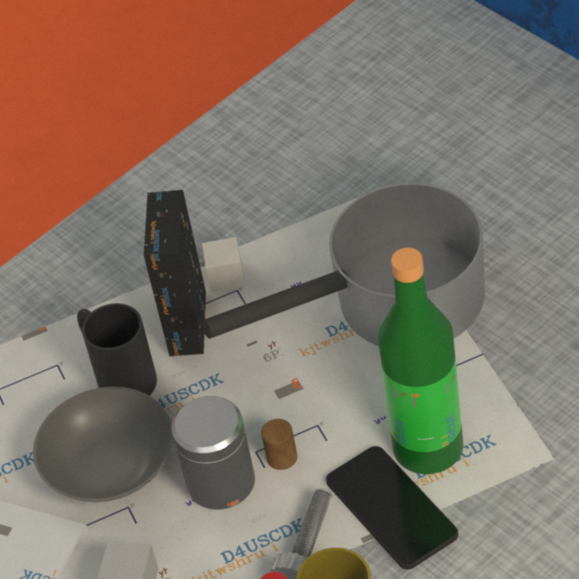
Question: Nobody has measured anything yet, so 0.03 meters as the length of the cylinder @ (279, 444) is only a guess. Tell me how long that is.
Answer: roughly 0.06 meters

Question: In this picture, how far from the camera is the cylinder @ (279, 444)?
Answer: roughly 2.24 meters

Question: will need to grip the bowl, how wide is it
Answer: roughly 0.15 meters

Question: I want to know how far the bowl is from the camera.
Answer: roughly 2.33 meters

